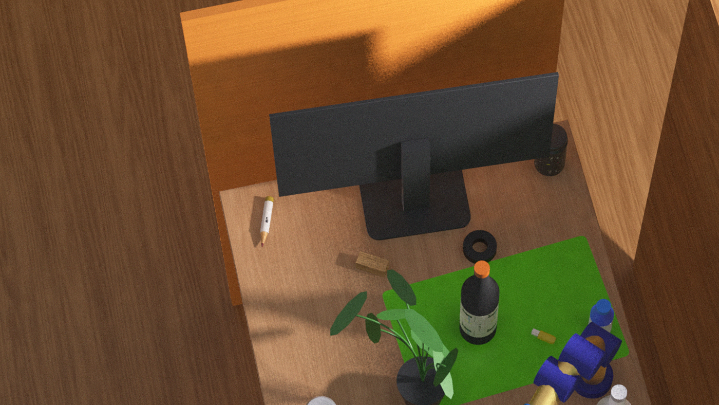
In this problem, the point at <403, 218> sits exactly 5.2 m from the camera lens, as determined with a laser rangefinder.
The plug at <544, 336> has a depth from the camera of 5.06 m.
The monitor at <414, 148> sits 4.95 m from the camera.
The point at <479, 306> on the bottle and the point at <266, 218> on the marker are 0.59 m apart.
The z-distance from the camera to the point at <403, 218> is 5.2 m.
